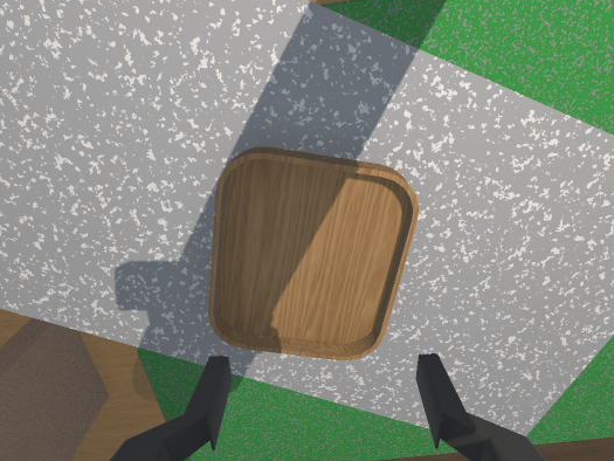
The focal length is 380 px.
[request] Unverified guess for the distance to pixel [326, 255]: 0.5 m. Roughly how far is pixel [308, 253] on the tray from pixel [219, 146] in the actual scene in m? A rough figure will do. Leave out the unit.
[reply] 0.14
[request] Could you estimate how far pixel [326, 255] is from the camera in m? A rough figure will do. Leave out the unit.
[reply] 0.4
